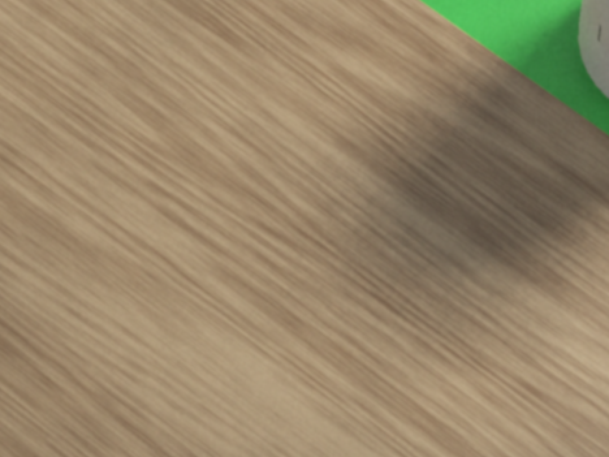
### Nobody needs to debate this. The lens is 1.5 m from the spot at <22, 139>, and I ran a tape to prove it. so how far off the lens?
1.5 m

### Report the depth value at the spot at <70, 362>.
1.46 m

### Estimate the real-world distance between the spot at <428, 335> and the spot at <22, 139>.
0.15 m

